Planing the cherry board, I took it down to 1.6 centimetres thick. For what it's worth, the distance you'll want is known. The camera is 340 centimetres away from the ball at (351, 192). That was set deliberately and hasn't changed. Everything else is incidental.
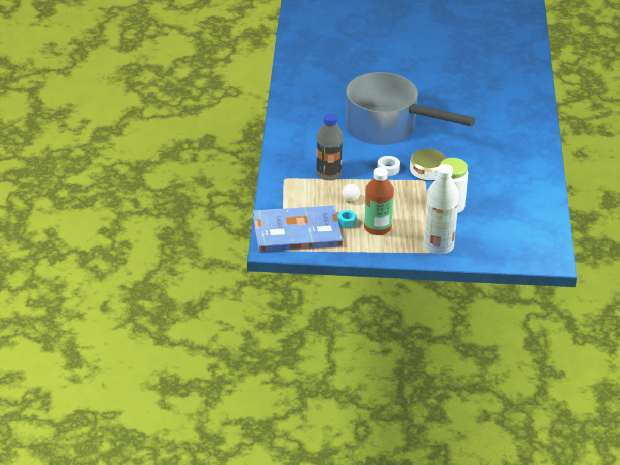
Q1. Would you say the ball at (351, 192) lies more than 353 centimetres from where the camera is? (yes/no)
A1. No

